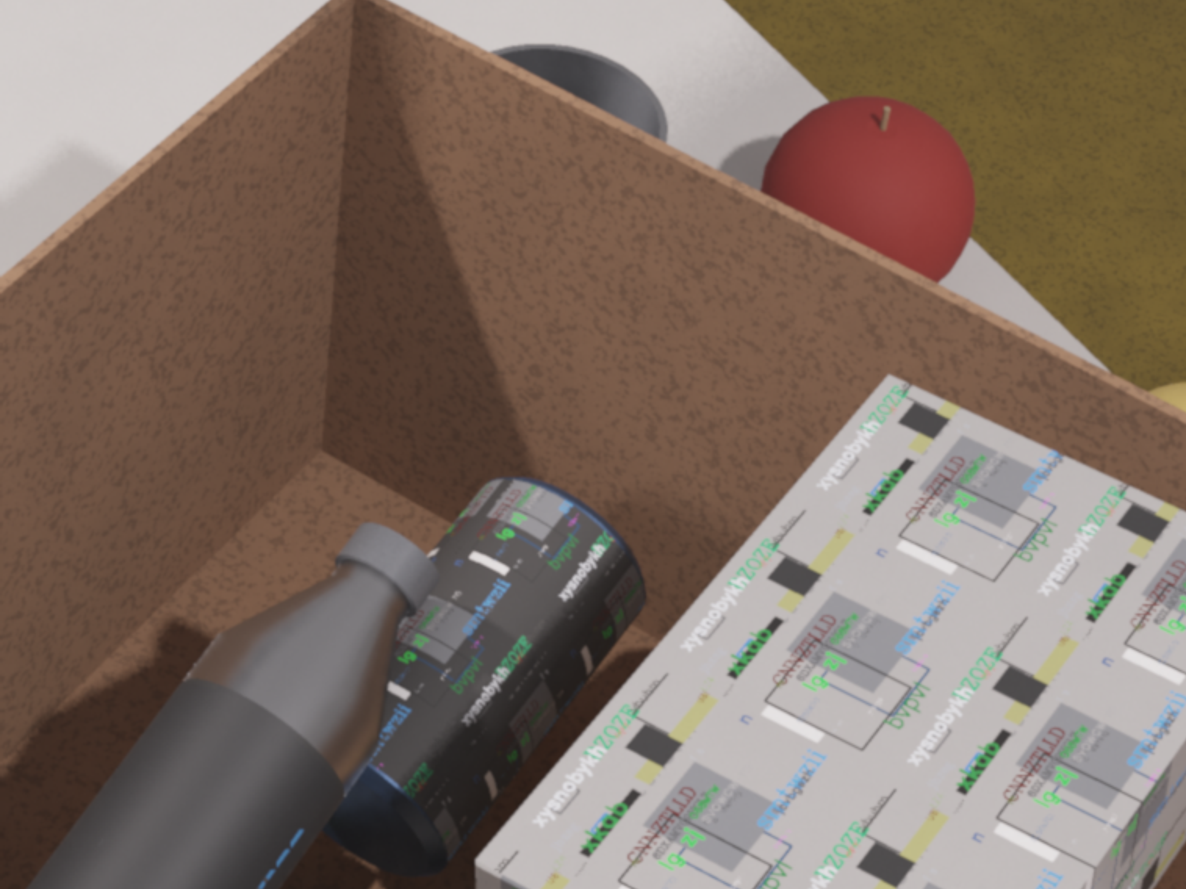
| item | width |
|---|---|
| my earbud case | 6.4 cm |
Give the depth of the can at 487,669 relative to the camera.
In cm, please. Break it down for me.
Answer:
Real size ≈ 5.8 cm
Opposite edges: (399, 626), (543, 736)
Apparent size = √((543 − 399)² + (736 − 626)²) = 181 px
Focal length ≈ 3720 px
Depth = focal length × real size ÷ apparent size = 3720 × 5.8 ÷ 181 = 119.2 cm
